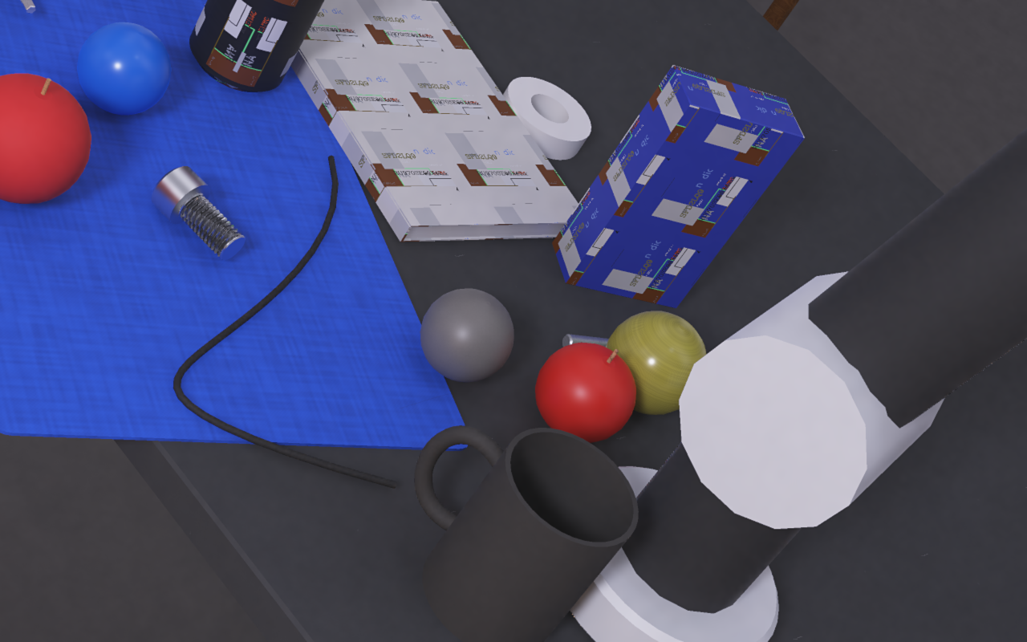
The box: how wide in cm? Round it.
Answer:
approximately 10 centimetres
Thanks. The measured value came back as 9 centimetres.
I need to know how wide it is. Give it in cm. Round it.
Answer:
9 centimetres
